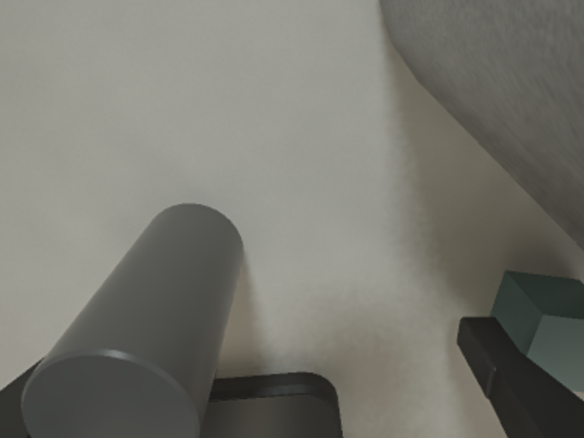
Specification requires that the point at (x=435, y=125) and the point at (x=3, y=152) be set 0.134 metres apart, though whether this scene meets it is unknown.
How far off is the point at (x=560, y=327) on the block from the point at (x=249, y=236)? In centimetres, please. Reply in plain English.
A straight line from the point at (x=560, y=327) on the block to the point at (x=249, y=236) would be 7.5 cm long.

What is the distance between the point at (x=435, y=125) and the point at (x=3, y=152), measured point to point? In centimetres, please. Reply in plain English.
The point at (x=435, y=125) and the point at (x=3, y=152) are 10.6 cm apart.

